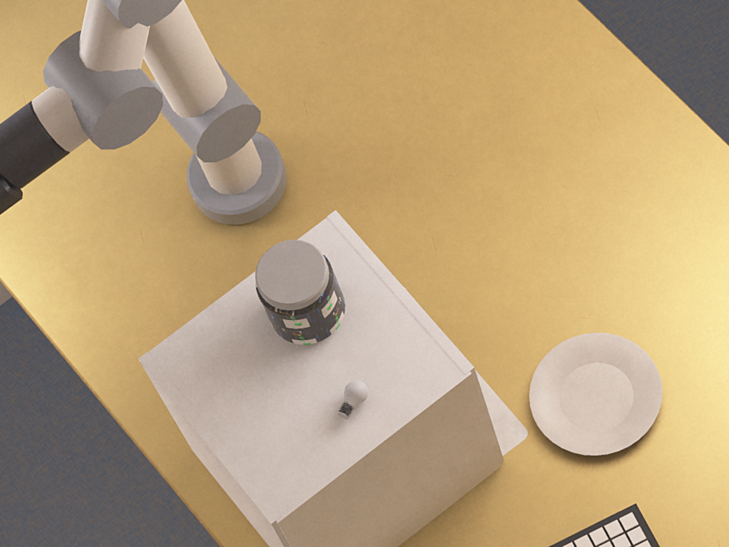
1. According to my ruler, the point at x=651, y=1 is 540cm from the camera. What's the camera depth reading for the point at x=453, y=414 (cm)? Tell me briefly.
382cm from the camera.
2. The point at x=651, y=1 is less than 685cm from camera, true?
Yes.
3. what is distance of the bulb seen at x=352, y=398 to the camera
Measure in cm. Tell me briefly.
374cm from the camera.
